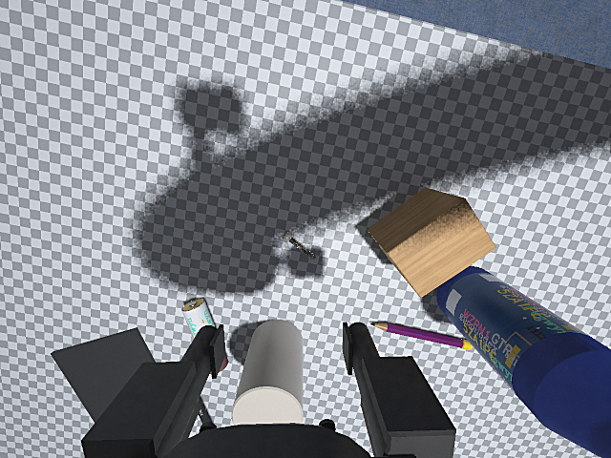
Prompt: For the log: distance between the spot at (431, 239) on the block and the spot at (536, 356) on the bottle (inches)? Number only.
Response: 3.4

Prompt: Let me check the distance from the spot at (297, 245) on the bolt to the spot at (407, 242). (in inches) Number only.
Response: 3.8

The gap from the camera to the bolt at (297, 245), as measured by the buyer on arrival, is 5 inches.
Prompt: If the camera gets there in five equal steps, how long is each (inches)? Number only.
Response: 1

